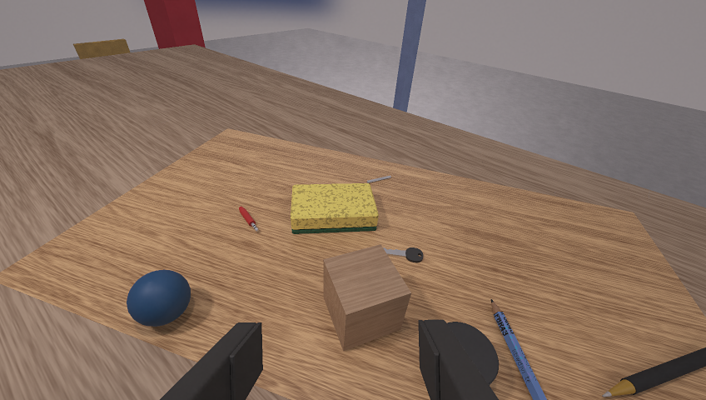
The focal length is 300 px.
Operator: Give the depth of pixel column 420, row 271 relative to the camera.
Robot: 11.9 in
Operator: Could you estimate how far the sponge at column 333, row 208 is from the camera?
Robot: 13 in
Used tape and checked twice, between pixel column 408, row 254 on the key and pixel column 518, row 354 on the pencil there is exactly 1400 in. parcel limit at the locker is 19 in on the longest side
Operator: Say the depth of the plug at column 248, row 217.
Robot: 13.3 in
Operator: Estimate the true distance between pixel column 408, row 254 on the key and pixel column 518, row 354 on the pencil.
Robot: That 1400 in doesn't fit this picture. I'd estimate 4.9 in.
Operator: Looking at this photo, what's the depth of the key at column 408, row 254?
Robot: 12.4 in
